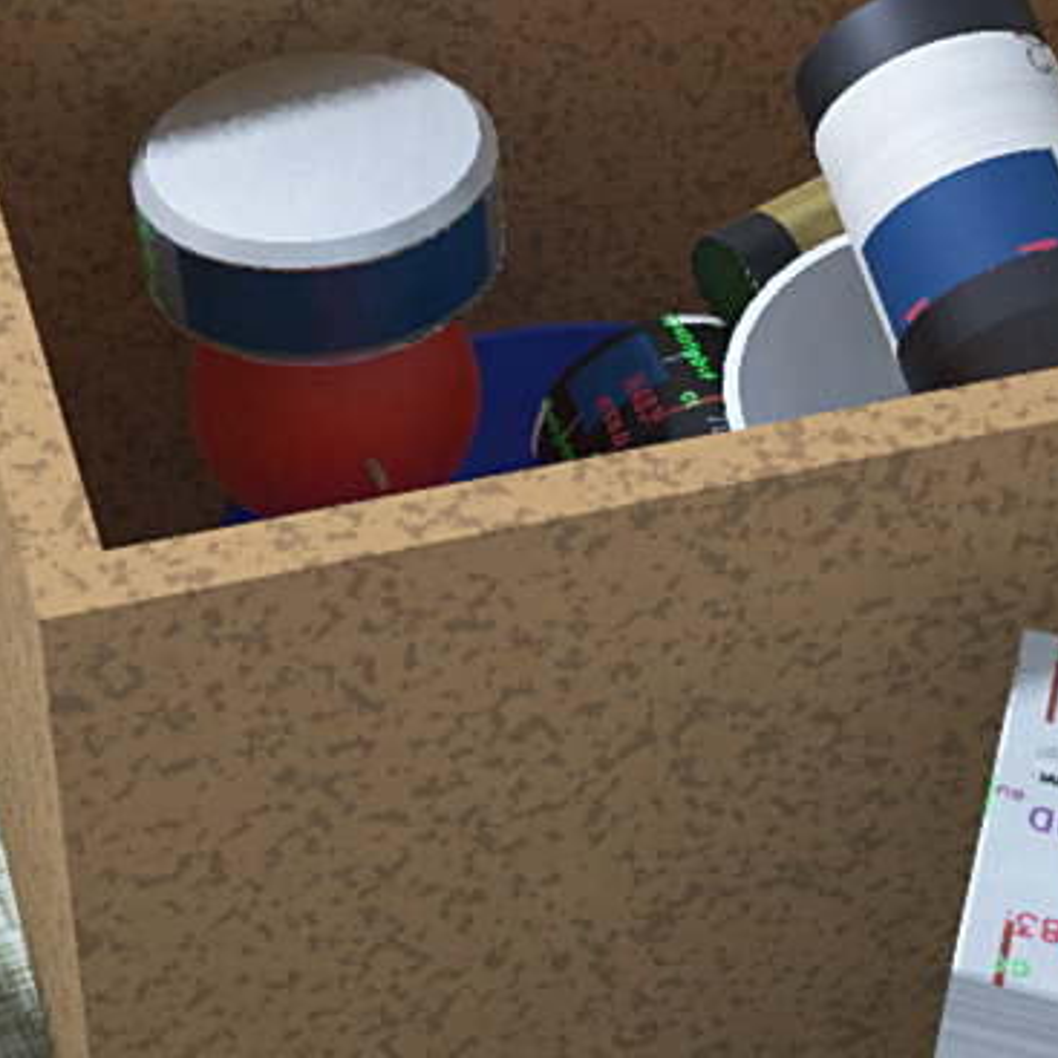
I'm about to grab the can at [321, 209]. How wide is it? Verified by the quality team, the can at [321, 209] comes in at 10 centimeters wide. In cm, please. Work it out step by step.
True size = 10.0 cm (given)
So the width is 10.0 cm.
